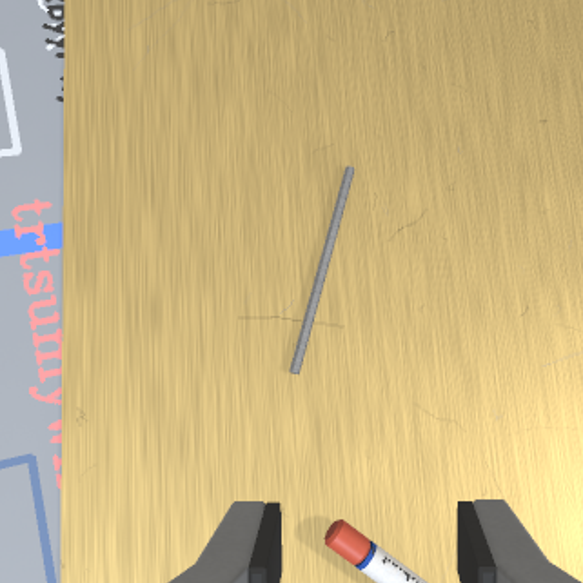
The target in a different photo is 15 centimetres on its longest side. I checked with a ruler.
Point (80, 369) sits 19 centimetres from the camera.
